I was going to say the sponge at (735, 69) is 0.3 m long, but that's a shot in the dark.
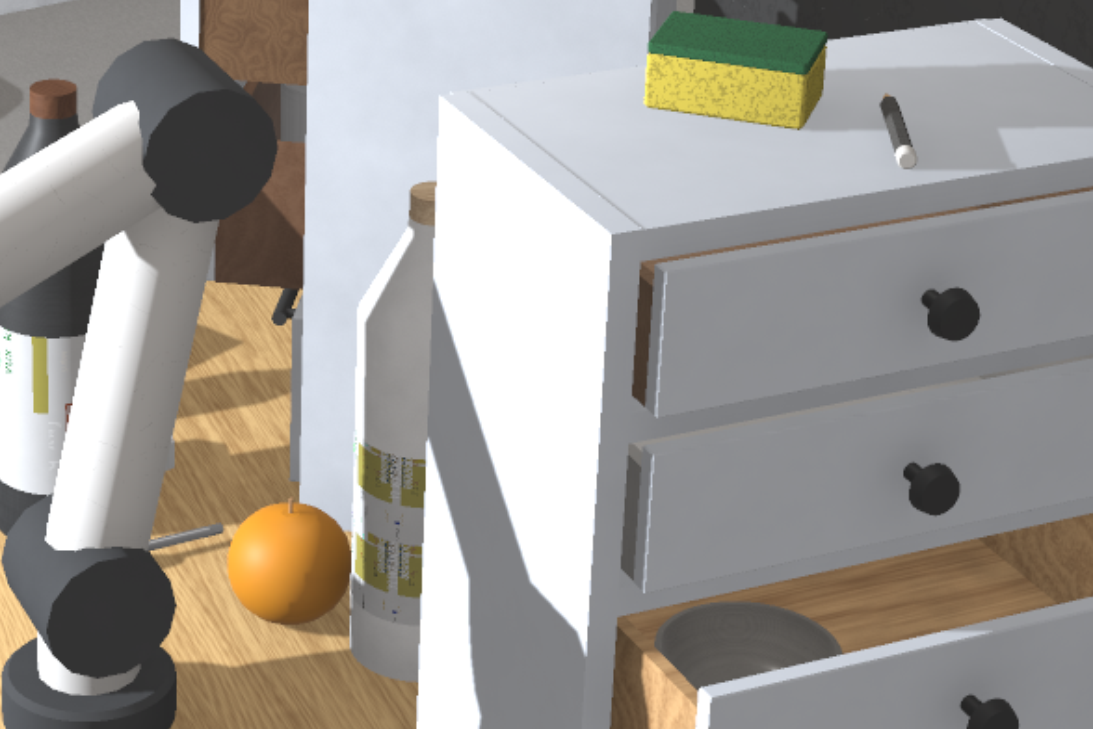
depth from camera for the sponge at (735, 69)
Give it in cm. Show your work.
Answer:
True span ≈ 9.3 cm
Edges: (648, 57), (823, 82)
Span in pixels = √((823 − 648)² + (82 − 57)²) = 177 px
Focal length ≈ 2980 px
Depth = focal length × true span / span in pixels = 2980 × 9.3 / 177 = 156.6 cm
